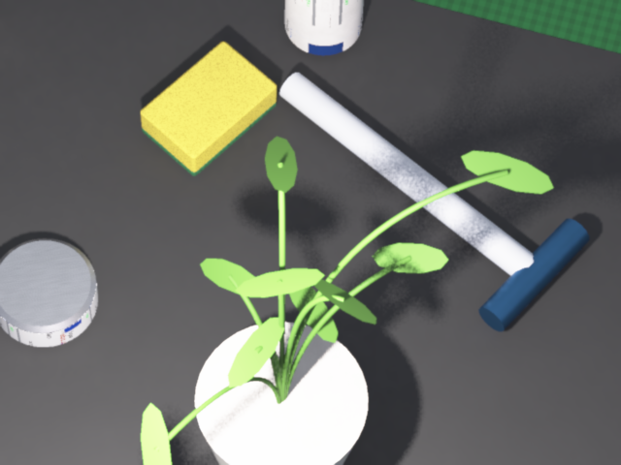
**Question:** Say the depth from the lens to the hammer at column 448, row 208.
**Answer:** 6.9ft

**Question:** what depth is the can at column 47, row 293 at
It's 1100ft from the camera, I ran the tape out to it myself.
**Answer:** Roughly 6.7ft. The 1100ft figure must have the wrong number or unit.

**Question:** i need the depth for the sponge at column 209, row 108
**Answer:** 7ft

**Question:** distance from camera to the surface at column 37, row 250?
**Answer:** 6.8ft

